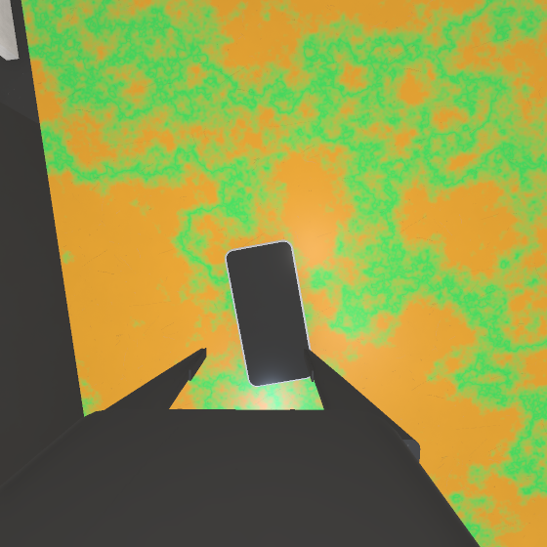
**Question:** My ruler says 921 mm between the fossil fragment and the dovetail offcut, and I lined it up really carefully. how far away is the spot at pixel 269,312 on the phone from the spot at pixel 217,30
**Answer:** around 286 mm

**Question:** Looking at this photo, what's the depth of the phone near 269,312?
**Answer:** around 236 mm

